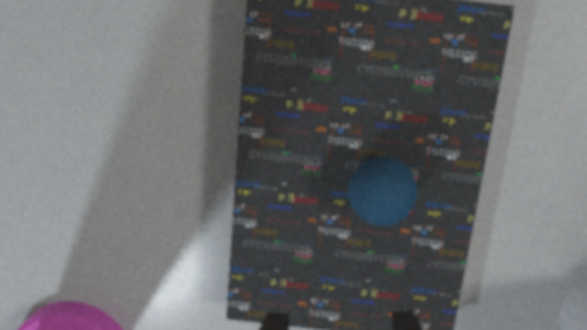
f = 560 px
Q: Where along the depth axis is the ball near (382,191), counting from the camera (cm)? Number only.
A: 32.5
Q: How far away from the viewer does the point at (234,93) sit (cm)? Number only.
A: 39
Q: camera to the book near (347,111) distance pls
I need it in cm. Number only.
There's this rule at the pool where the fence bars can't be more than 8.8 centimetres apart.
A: 35.5
